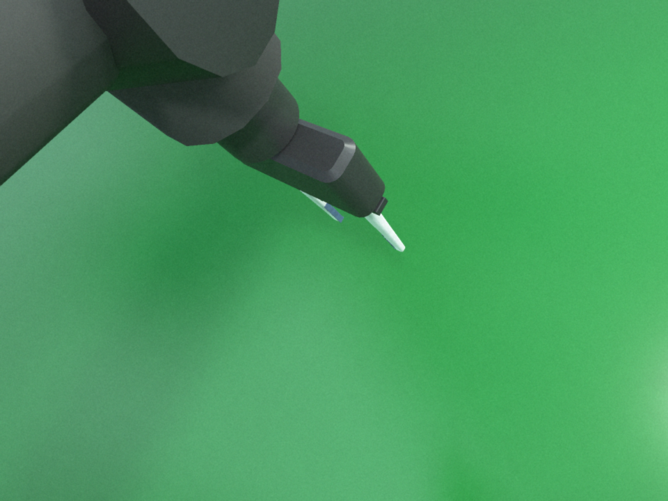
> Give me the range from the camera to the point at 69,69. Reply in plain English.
In camera coordinates, the point at 69,69 has a depth of 12.8 cm.
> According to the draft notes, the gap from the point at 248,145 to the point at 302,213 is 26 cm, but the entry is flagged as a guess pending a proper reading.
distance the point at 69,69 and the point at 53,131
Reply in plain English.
From the point at 69,69 to the point at 53,131 it is 1.9 cm.
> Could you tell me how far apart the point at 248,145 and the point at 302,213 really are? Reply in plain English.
Going straight from the point at 248,145 to the point at 302,213 covers 57.1 cm.
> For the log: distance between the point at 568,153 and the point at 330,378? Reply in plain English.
The distance from the point at 568,153 to the point at 330,378 is 45.4 cm.
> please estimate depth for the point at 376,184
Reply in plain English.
The point at 376,184 sits 26.7 cm from the camera.
